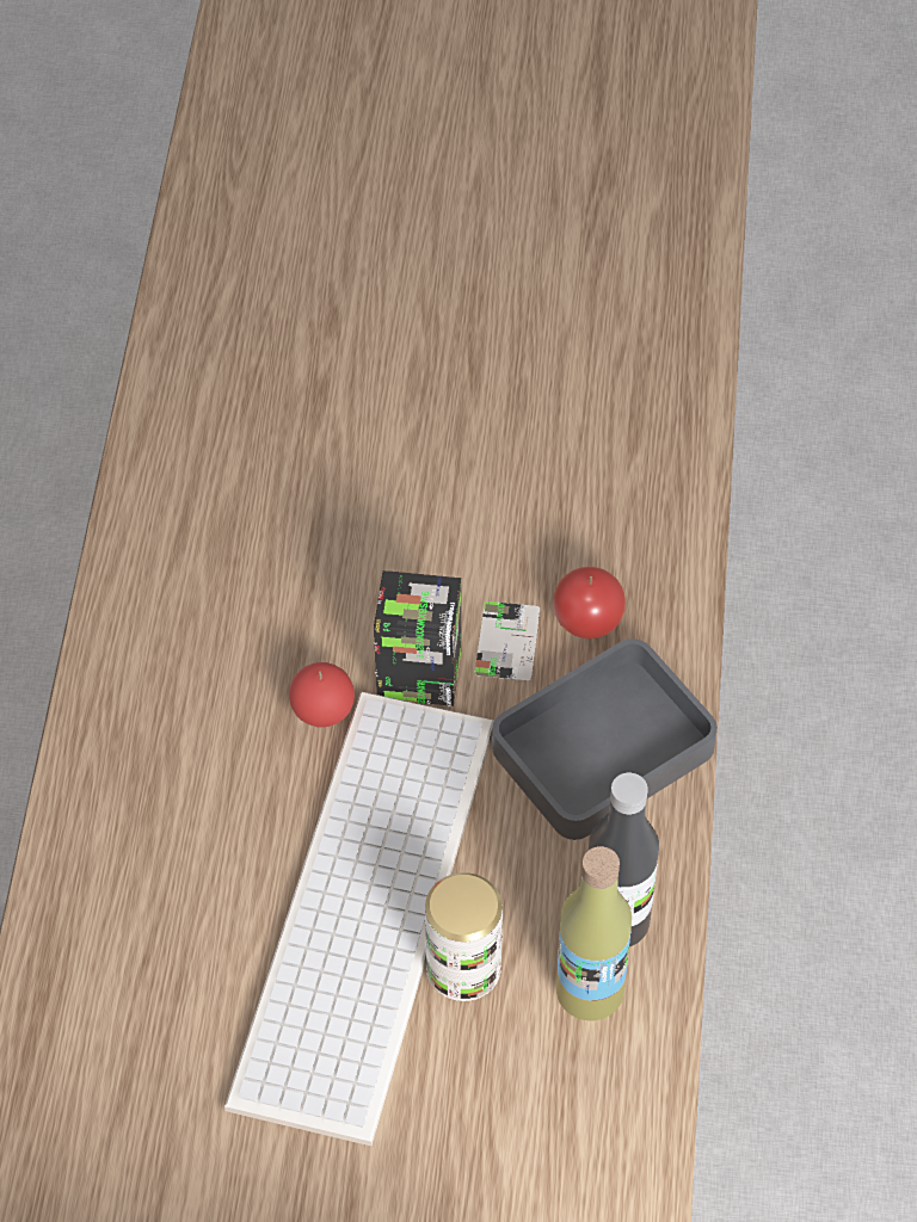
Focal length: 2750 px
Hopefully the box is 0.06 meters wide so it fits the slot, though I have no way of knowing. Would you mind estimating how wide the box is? 0.08 meters
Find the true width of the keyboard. 0.12 meters
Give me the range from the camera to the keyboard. 2.45 meters
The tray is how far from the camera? 2.57 meters
